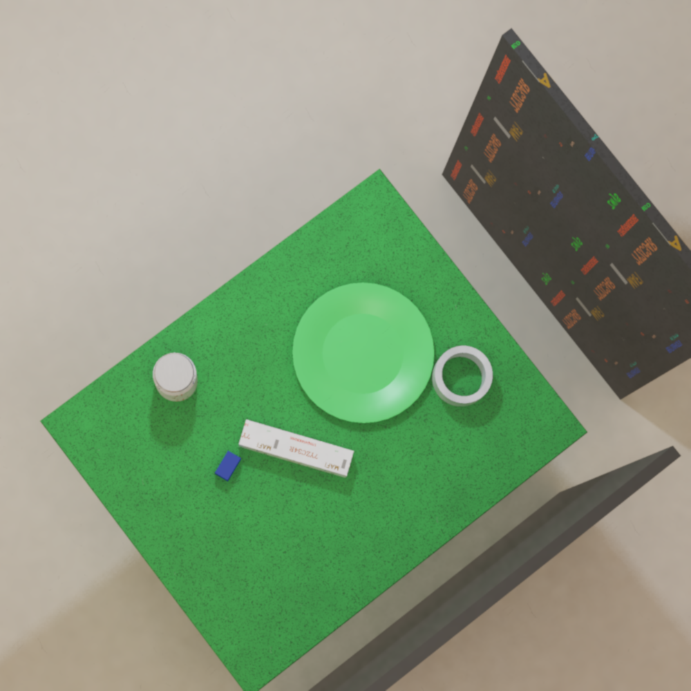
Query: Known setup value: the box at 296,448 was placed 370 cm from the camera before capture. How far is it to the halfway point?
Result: 185 cm
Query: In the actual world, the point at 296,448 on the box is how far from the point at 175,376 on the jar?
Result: 30 cm
